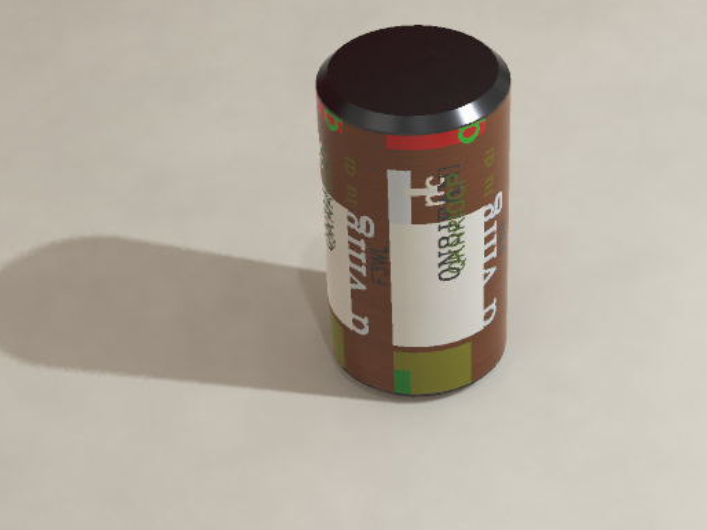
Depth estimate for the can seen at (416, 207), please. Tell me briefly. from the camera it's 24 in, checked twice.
Seen from the camera, the can seen at (416, 207) lies at a depth of 24 in.
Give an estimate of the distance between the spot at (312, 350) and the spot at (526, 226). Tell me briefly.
Measured in 3D, the distance from the spot at (312, 350) to the spot at (526, 226) is 5 in.
